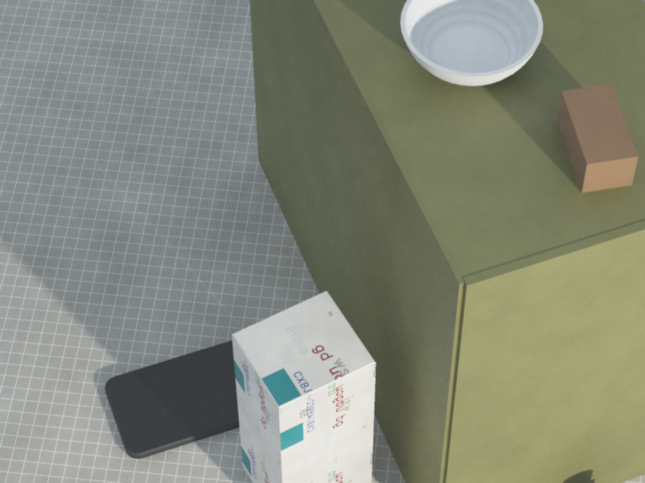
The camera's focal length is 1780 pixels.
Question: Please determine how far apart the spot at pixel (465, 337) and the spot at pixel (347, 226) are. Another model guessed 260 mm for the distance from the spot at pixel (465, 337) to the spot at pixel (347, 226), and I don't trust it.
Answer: Around 220 mm.

